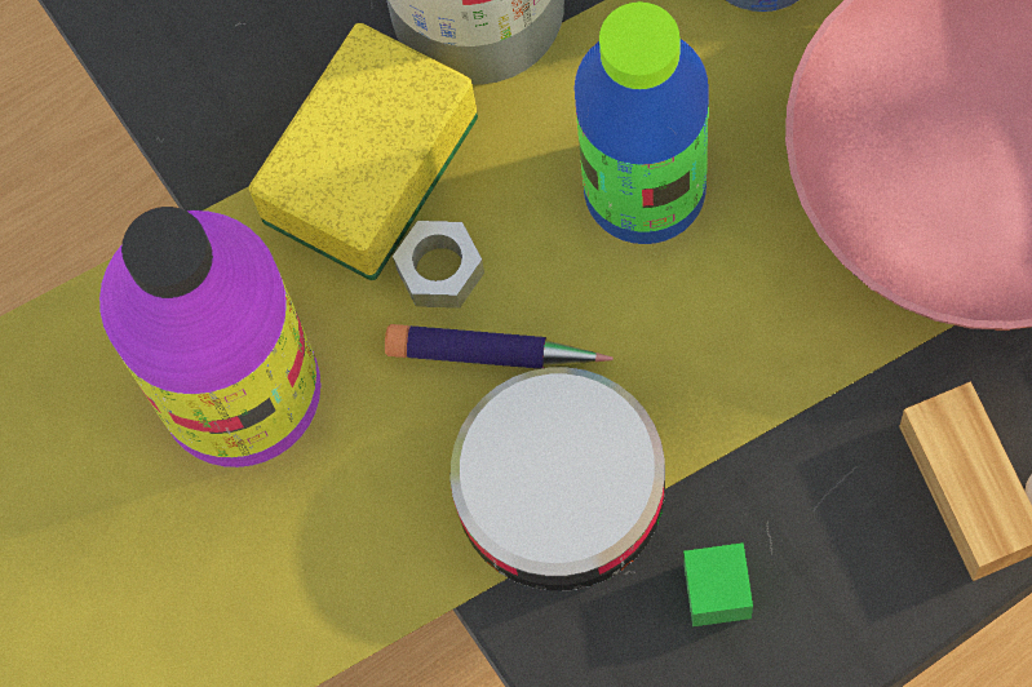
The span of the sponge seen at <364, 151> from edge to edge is 0.06 meters.
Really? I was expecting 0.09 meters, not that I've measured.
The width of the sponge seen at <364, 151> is 0.06 meters.
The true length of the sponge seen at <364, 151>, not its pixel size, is 0.09 meters.
